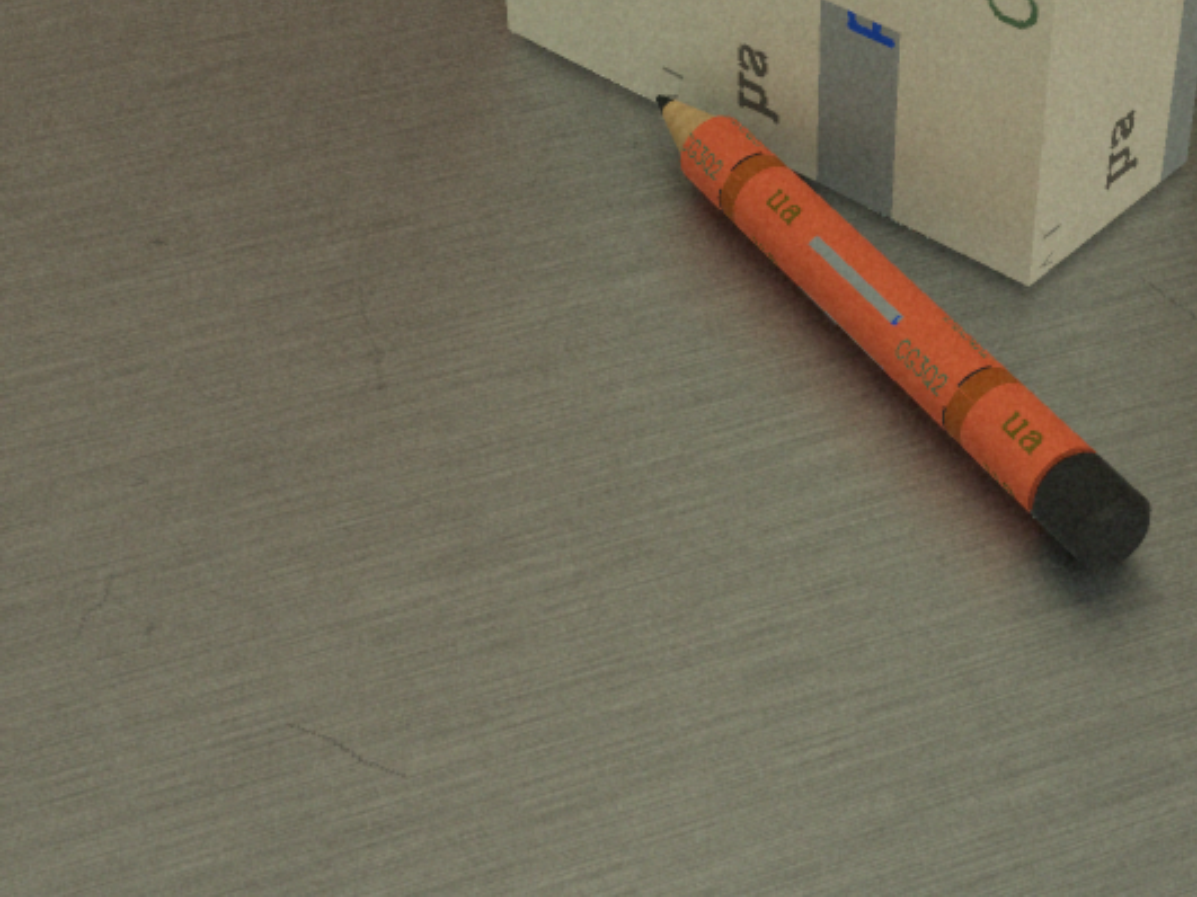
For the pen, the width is 1 cm.
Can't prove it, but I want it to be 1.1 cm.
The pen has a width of 1 cm.
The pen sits 29.9 cm from the camera.
